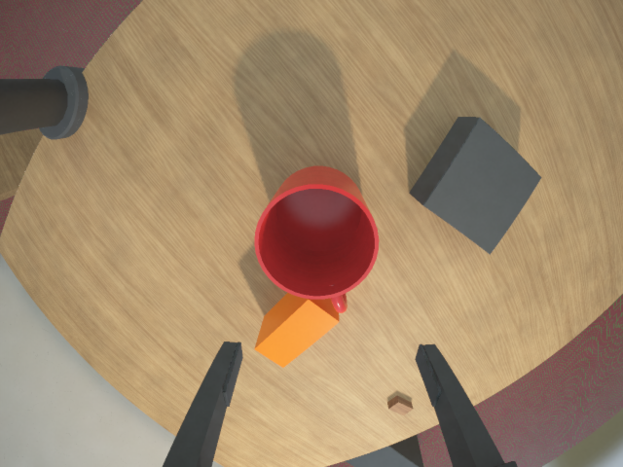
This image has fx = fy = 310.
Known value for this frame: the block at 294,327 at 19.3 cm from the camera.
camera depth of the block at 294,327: 19.3 cm
